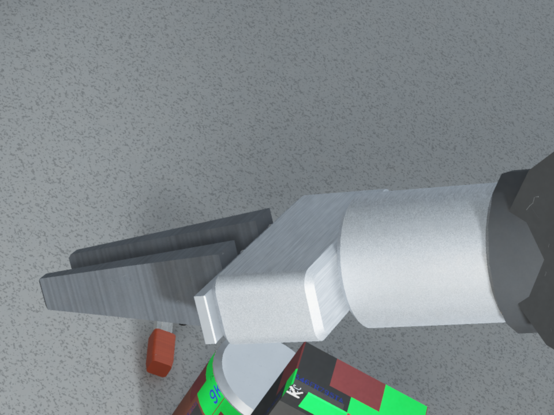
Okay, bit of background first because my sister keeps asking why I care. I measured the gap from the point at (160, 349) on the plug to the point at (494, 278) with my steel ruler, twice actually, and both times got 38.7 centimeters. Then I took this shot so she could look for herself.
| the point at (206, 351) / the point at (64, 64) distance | 22.9 centimeters. |
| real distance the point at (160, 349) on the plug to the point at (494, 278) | 38.7 centimeters. |
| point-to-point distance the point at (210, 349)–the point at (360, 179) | 22.2 centimeters. |
